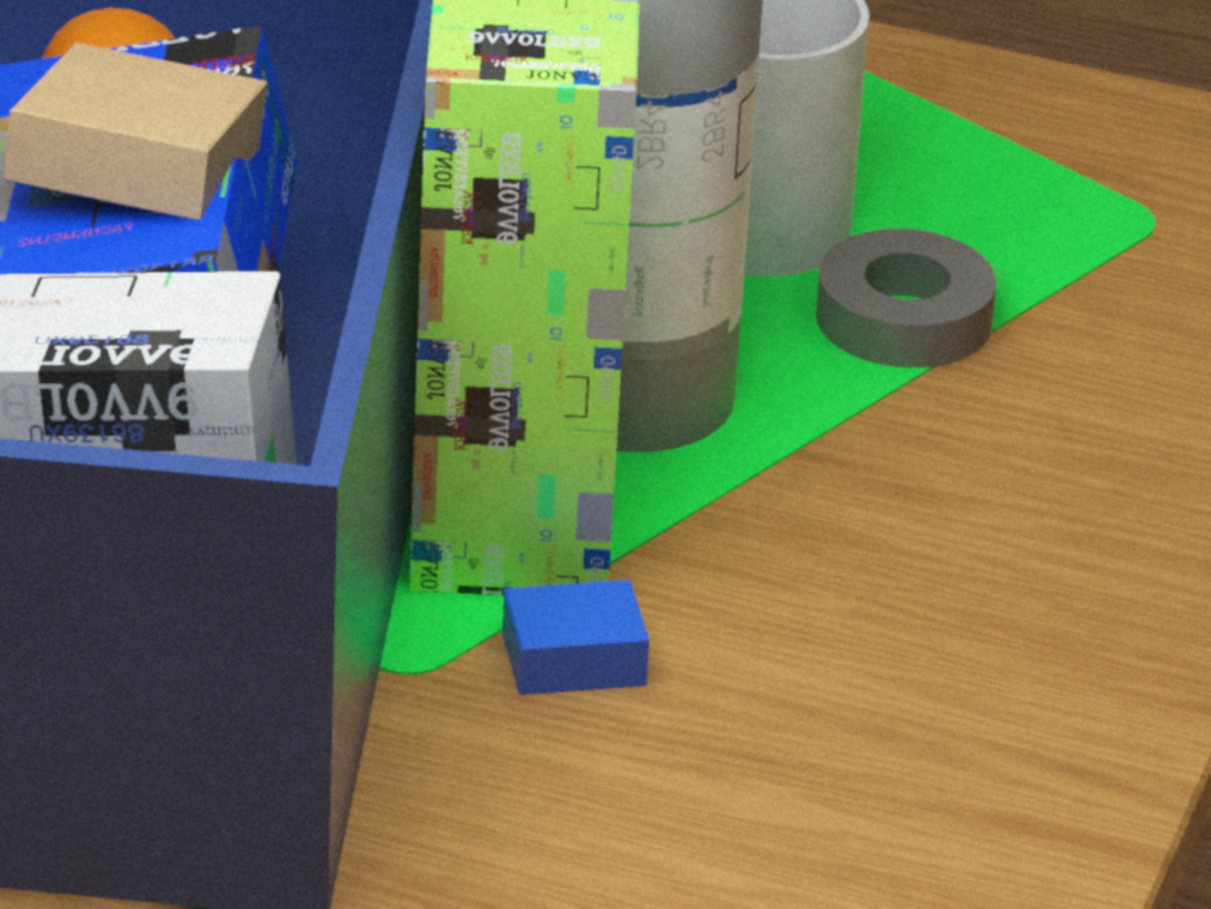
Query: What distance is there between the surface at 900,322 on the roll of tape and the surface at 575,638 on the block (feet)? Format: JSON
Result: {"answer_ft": 0.8}
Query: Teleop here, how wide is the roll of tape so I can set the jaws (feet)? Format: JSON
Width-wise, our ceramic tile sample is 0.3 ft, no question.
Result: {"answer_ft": 0.2}
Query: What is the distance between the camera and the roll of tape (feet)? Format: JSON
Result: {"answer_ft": 6.9}
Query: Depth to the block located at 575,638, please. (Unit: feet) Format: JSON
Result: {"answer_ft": 6.4}
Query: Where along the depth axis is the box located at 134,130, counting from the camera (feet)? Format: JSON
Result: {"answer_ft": 6.4}
